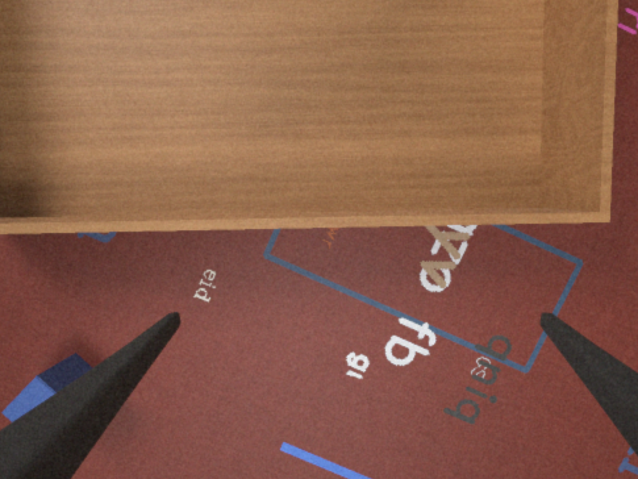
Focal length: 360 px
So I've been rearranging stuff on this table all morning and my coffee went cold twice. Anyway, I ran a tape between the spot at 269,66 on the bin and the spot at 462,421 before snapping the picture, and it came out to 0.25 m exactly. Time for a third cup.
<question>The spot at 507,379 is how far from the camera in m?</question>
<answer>Around 0.223 m.</answer>
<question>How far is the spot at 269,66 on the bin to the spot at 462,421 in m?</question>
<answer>0.25 m.</answer>
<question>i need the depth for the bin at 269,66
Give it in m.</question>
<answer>Around 0.206 m.</answer>
